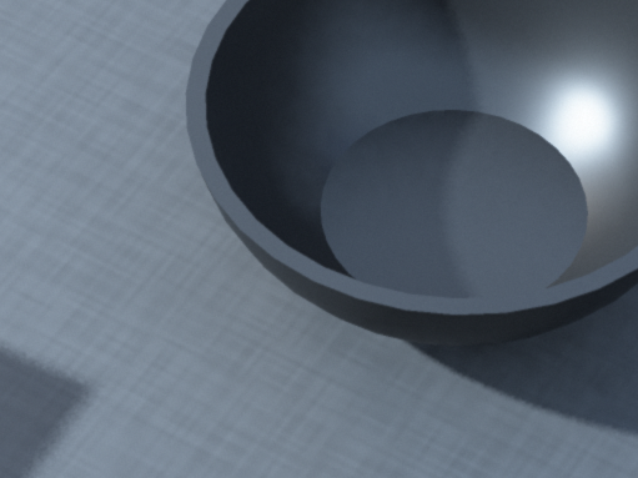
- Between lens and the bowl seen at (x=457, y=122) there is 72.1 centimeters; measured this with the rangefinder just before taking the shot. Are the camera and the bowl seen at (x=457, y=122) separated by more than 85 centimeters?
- No
